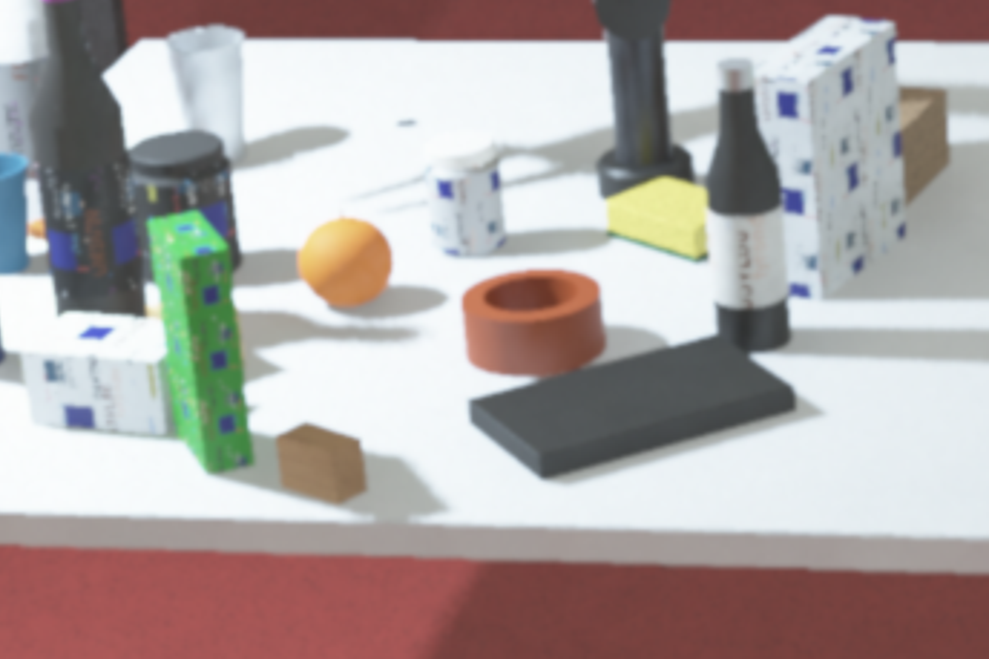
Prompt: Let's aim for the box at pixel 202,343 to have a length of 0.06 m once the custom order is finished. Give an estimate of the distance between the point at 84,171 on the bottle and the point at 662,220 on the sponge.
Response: 0.48 m.

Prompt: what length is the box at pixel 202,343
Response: 0.19 m.

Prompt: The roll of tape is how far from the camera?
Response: 3.07 m.

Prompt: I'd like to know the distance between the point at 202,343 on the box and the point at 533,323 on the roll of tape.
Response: 0.28 m.

